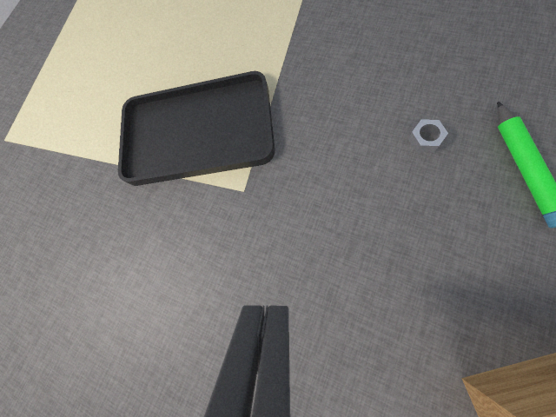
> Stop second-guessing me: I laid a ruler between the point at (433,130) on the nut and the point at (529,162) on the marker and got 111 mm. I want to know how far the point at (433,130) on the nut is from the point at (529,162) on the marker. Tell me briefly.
111 mm
